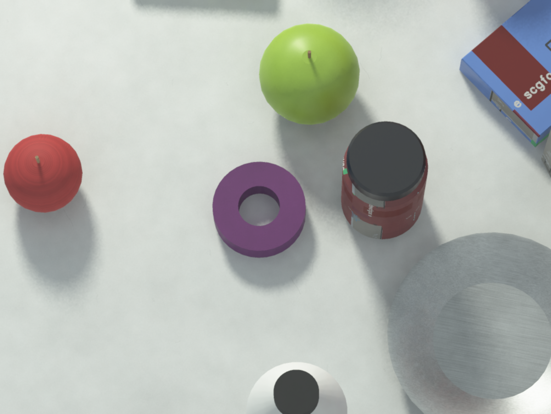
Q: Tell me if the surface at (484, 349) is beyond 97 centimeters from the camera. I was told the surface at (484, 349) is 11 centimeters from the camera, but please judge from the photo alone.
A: Yes
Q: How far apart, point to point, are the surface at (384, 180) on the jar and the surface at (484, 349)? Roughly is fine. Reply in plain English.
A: 16 centimeters
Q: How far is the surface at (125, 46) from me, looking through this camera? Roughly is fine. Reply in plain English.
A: Roughly 165 centimeters from the viewpoint.
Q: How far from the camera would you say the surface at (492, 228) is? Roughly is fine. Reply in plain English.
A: Roughly 160 centimeters from the viewpoint.
